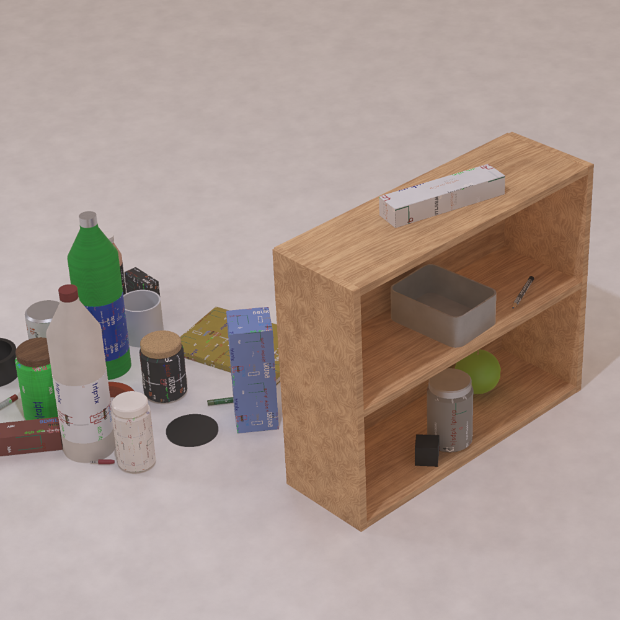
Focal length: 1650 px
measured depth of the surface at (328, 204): 3.5 m
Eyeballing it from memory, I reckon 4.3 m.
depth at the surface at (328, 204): 3.5 m
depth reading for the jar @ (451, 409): 2.6 m
